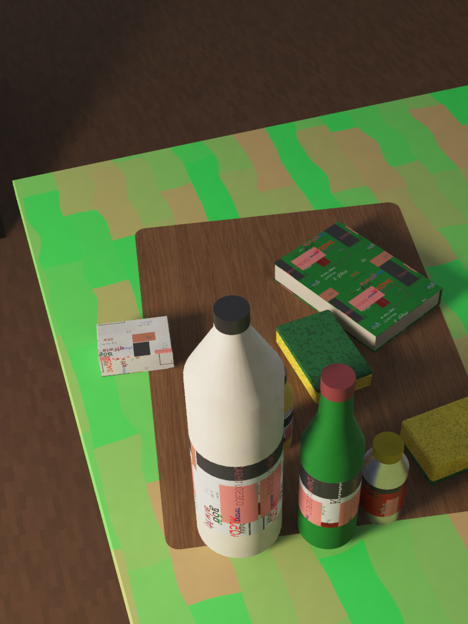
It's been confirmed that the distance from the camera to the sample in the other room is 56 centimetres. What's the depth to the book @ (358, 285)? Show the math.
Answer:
True span: about 17.9 cm
Edge pixels: (303, 244), (413, 324)
Span in pixels = sqrt((413 - 303)^2 + (324 - 244)^2) = 136 px
Focal length: about 980 px
Distance from the camera = focal length * true span / span in pixels = 980 * 17.9 / 136 = 129.0 cm
